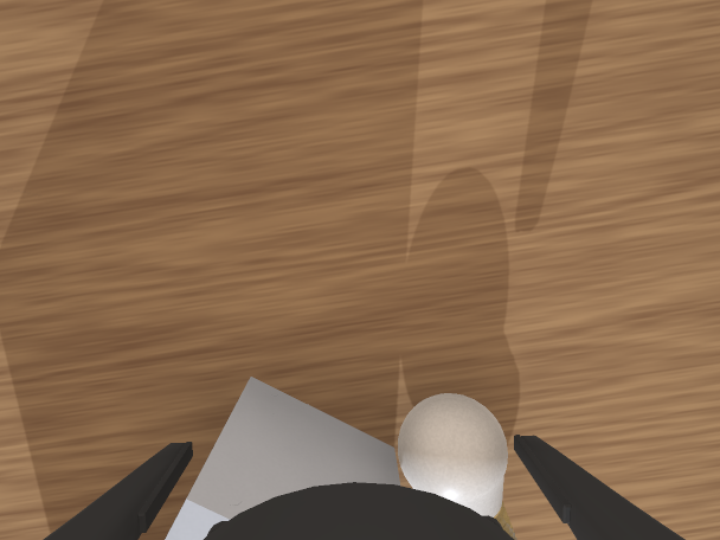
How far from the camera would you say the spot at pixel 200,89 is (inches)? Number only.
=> 5.5
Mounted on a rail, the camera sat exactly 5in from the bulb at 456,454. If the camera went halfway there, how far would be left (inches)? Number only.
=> 2.5
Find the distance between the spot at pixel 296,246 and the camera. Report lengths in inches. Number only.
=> 5.8
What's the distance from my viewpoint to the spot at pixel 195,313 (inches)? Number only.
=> 5.9
